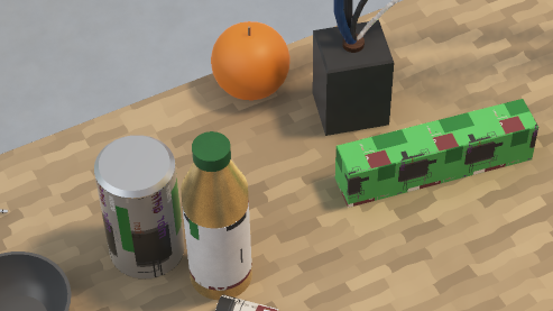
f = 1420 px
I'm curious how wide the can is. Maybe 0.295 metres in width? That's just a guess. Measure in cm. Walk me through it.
Depth ≈ 117.3 cm
Edge pixels: (102, 213), (178, 200)
Size in the image = √((178 − 102)² + (213 − 200)²) = 77 px
Actual size = depth × size in the image ÷ focal length = 117.3 × 77 ÷ 1420 = 6.4 cm
